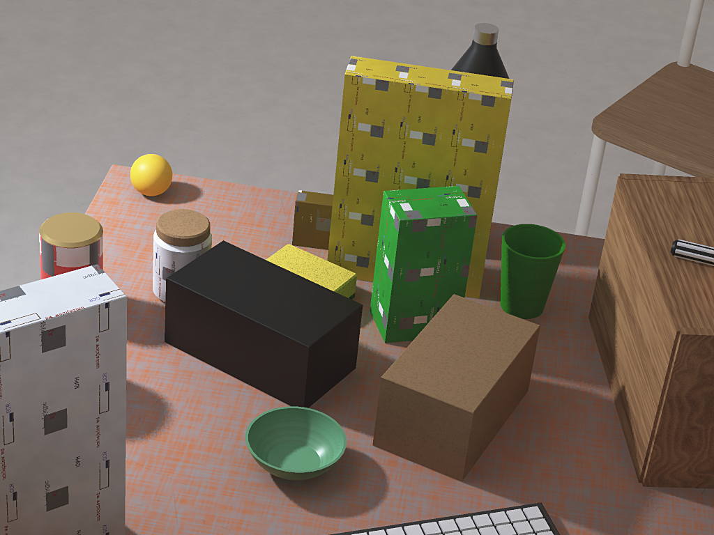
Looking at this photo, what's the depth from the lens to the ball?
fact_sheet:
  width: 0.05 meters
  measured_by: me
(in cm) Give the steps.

Actual size = 5.0 cm (as stated)
Edge pixels: (130, 175), (171, 175)
Apparent size = 171 − 130 = 41 px
Focal length ≈ 1570 px
Distance = focal length × actual size / apparent size = 1570 × 5.0 / 41 = 191.5 cm
